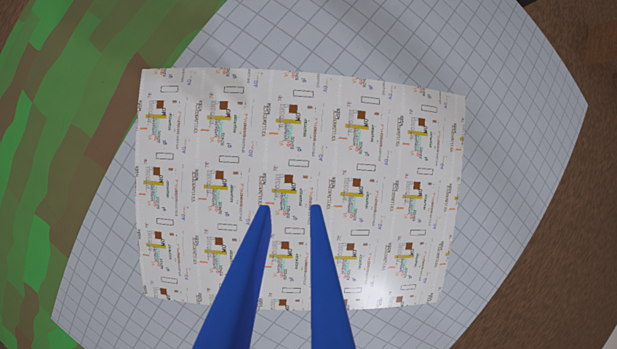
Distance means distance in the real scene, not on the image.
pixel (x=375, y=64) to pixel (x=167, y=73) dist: 0.18 metres
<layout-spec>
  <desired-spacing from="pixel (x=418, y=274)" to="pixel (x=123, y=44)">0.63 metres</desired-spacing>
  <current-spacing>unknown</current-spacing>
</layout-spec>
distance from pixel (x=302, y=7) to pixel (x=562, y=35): 2.16 metres
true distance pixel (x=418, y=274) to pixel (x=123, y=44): 0.35 metres
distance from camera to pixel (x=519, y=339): 1.44 metres
